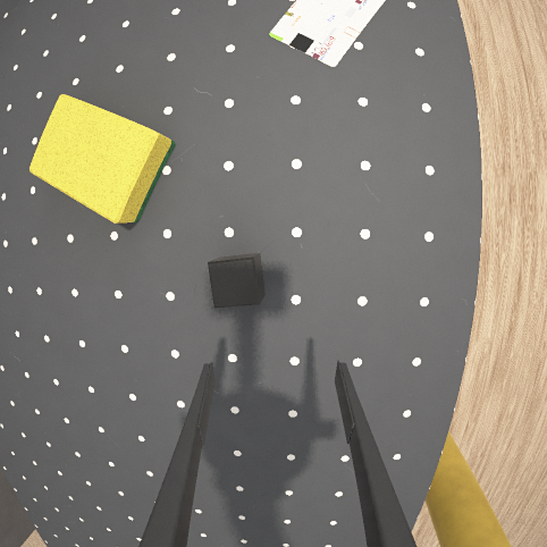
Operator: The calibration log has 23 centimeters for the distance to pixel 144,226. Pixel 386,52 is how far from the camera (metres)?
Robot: Pixel 386,52 has a depth from the camera of 0.192 meters.
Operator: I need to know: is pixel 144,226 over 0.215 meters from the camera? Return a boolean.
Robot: true
